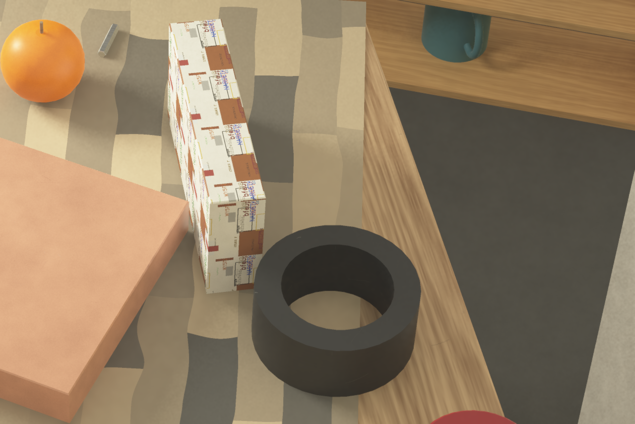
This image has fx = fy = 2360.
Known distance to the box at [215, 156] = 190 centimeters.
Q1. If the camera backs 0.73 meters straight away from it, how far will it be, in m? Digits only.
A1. 2.63

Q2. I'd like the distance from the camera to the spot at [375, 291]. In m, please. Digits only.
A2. 1.93

